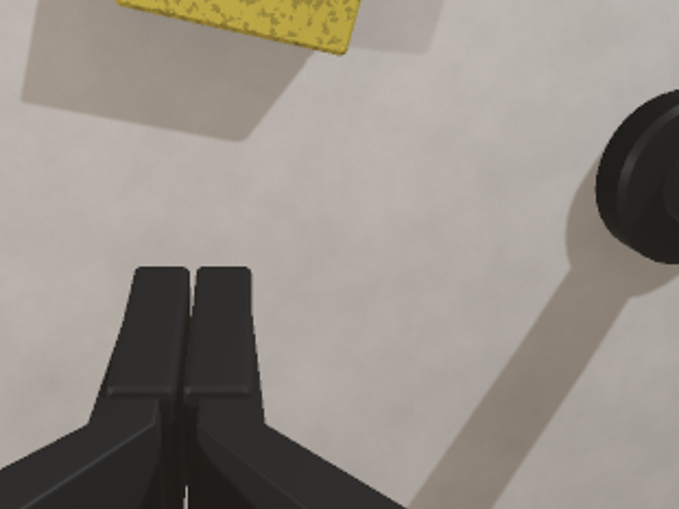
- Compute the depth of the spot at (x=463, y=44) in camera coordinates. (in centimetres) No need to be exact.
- Around 36 cm
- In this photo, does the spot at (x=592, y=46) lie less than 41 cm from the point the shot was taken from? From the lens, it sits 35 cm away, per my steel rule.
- Yes
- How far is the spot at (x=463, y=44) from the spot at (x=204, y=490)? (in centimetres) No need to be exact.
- Around 28 cm
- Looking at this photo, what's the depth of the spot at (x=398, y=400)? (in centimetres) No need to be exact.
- Around 40 cm
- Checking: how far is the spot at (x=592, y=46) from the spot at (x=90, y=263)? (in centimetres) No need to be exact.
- Around 24 cm
